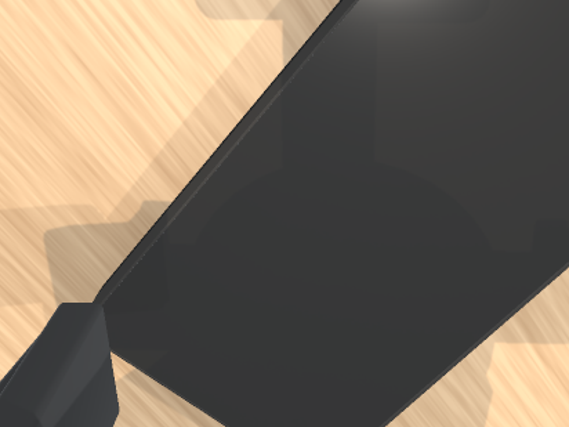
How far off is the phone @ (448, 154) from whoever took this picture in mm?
146
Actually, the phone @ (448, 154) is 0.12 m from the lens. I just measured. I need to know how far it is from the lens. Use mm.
120
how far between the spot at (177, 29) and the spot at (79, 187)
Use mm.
33
